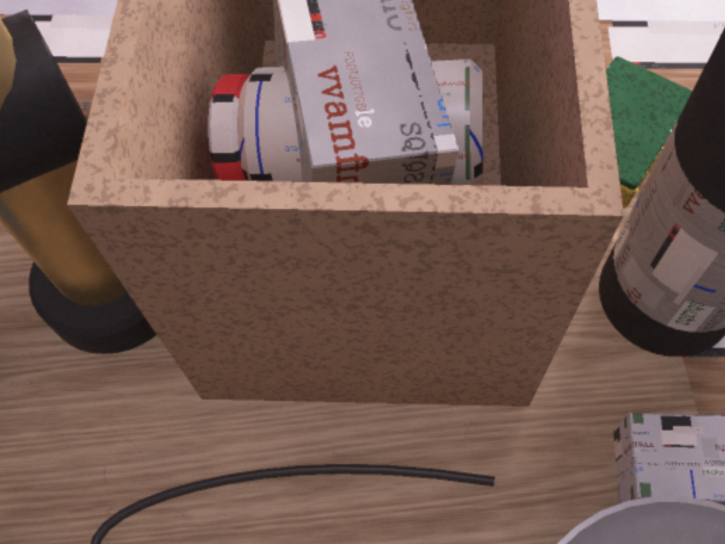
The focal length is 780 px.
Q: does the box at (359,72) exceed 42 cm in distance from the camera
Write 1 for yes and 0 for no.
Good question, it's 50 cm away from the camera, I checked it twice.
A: 1
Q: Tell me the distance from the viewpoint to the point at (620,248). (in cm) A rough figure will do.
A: 63 cm
